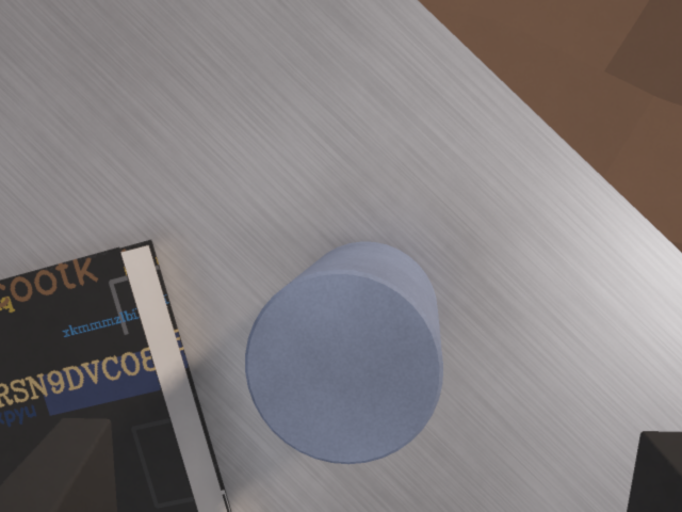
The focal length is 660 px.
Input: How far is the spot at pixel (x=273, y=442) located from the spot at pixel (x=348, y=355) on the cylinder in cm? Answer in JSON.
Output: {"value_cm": 10.1}
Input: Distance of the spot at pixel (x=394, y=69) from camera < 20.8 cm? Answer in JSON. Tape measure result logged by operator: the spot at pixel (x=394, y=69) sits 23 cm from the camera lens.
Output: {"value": false}
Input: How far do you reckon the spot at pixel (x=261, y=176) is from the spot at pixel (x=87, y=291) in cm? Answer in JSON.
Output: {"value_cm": 7.3}
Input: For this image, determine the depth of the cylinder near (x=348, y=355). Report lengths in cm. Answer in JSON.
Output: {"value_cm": 16.9}
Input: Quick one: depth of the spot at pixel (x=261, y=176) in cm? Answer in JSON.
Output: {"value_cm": 24}
